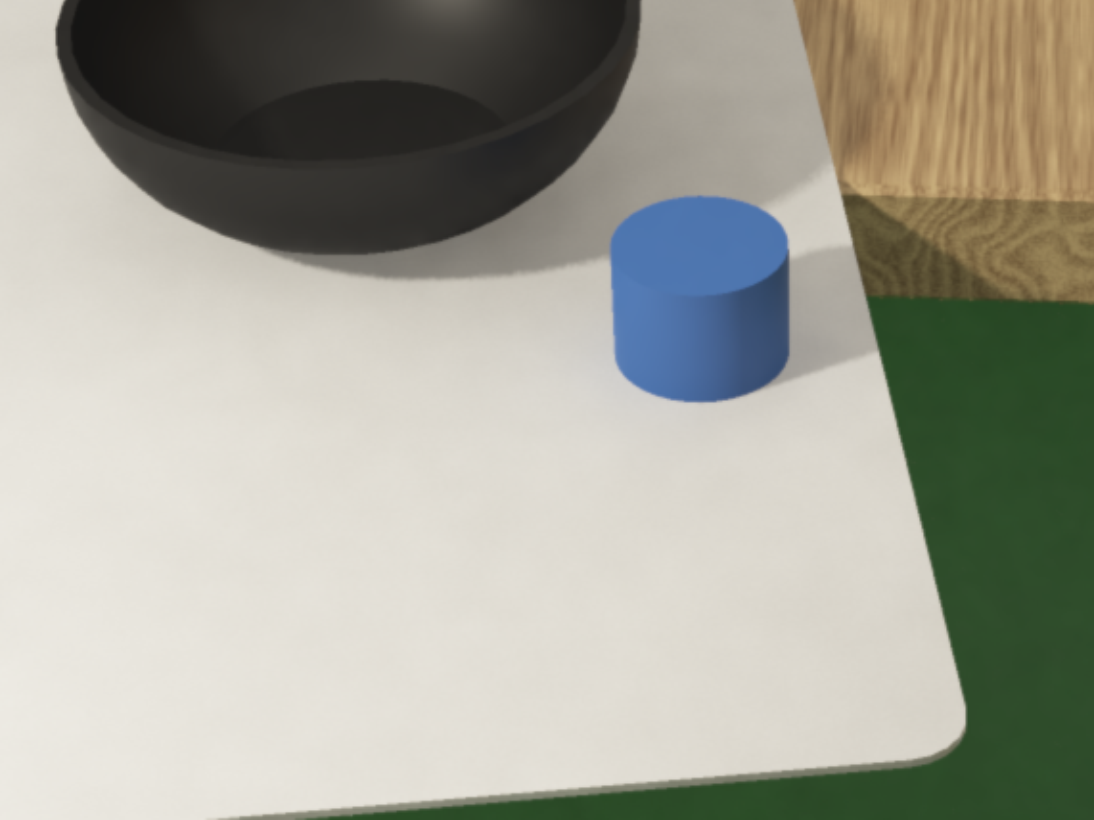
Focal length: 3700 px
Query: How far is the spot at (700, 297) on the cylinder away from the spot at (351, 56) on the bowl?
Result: approx. 136 mm
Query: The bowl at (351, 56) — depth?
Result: approx. 773 mm
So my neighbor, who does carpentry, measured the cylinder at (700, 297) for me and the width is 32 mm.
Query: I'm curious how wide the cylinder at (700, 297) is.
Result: 32 mm
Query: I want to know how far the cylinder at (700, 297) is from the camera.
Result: approx. 662 mm
